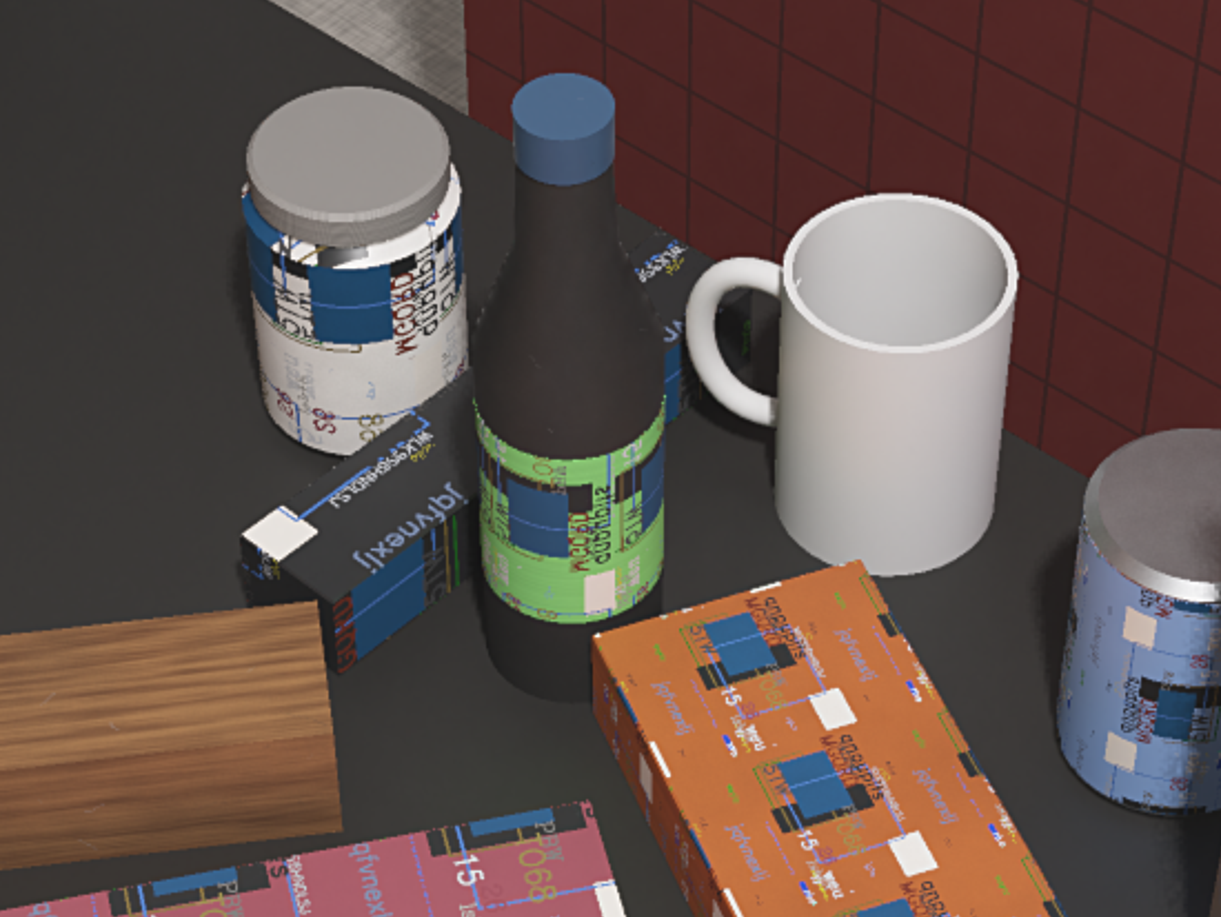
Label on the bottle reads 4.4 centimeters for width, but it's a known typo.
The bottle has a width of 5.8 centimeters.
